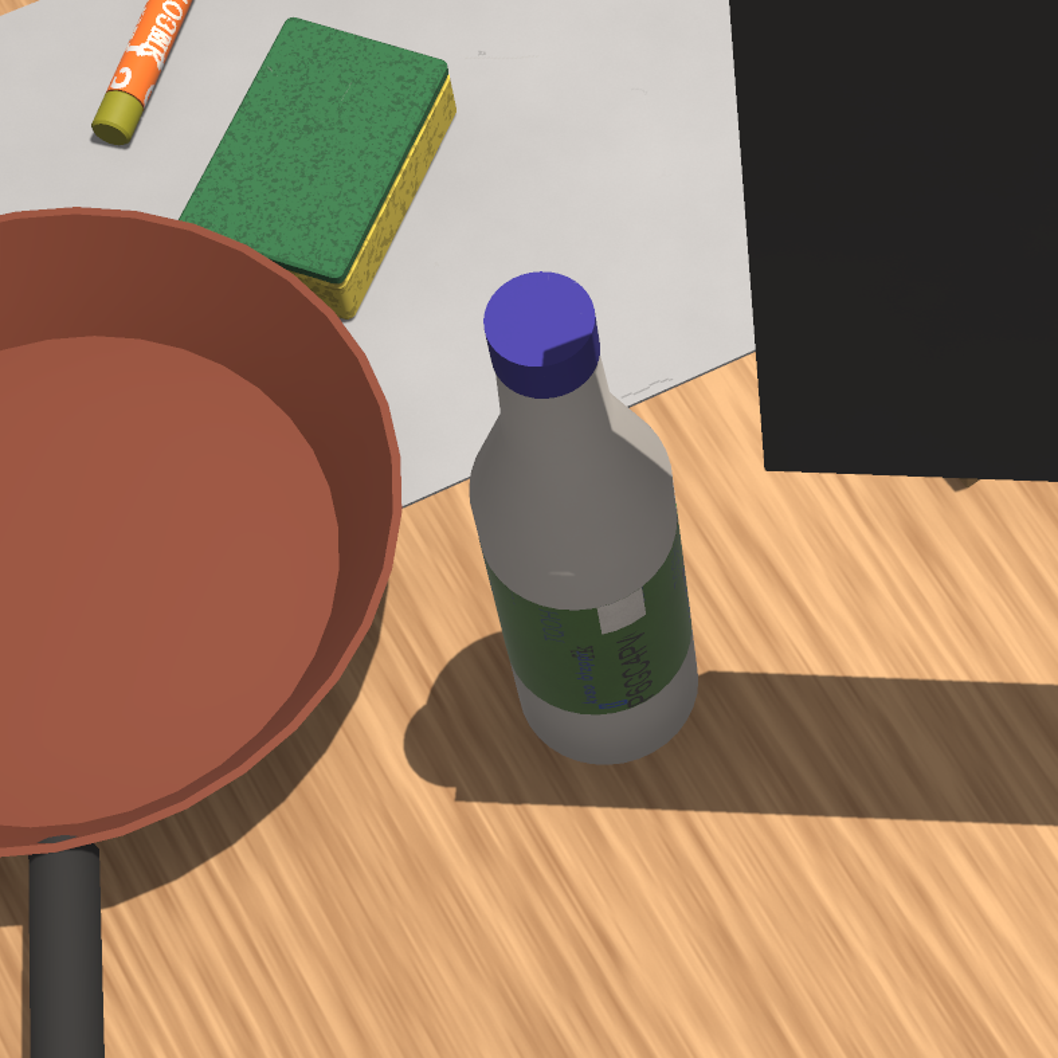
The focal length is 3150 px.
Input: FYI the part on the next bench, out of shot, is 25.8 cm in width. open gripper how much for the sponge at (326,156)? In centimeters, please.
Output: 6.9
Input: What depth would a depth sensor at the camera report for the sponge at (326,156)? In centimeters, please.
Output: 110.9
